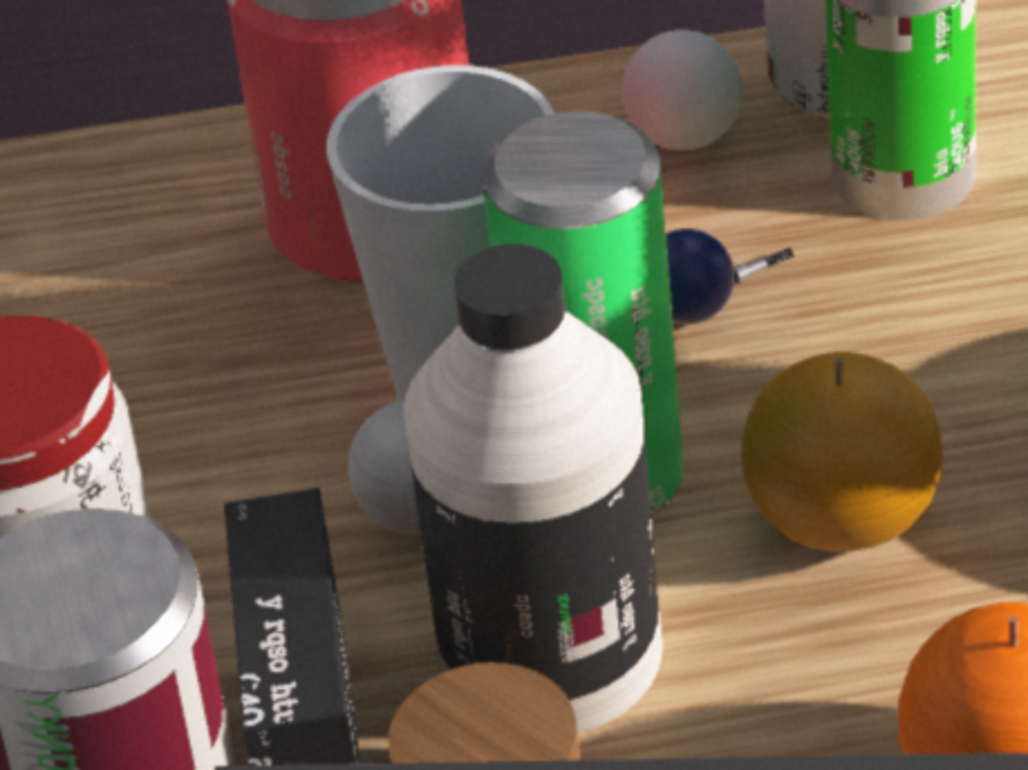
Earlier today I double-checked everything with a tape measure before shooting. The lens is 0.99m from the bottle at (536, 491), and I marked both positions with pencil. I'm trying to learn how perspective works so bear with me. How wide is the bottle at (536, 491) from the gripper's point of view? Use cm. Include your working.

Depth ~ 99.0 cm, as given
Opposite edges: (417, 501), (646, 478)
Span in pixels = sqrt((646 - 417)**2 + (501 - 478)**2) = 230 px
Focal length ~ 3500 px
Actual span = depth * span in pixels / focal length = 99.0 * 230 / 3500 = 6.5 cm
